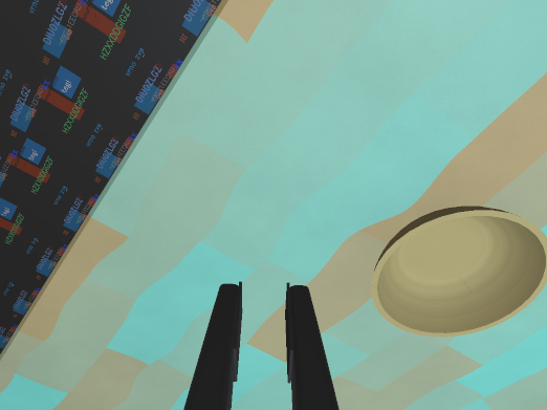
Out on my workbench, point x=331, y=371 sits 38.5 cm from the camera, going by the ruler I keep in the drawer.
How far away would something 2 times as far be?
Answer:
77 cm
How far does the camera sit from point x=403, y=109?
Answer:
around 24.1 cm
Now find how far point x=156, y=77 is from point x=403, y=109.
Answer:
around 114.7 cm
